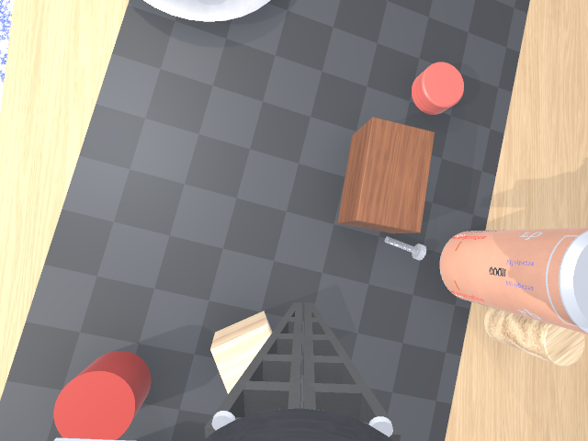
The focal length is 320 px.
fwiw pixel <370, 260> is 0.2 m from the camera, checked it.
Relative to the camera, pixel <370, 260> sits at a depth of 0.2 m.
